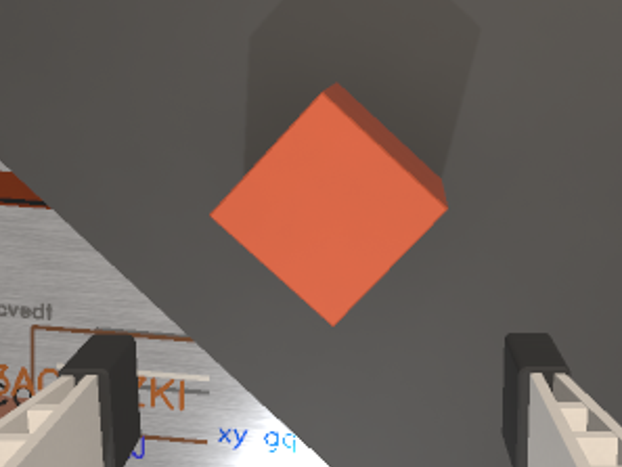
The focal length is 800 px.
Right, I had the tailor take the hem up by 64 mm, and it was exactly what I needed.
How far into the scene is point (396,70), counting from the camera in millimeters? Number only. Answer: 341
